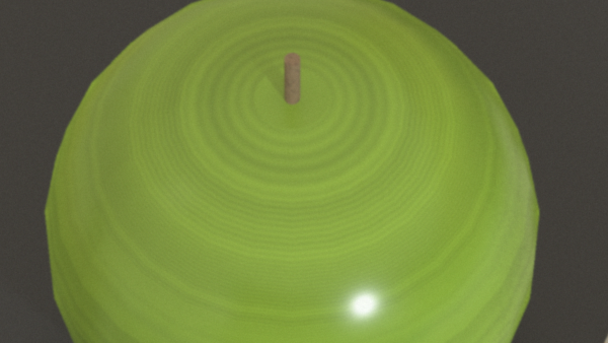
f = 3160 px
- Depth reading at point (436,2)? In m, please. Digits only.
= 0.593
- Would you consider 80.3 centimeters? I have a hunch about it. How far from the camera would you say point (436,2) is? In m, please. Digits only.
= 0.593
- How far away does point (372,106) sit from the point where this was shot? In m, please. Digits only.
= 0.49
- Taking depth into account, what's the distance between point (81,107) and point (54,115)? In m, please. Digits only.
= 0.065
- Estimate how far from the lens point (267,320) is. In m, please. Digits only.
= 0.483
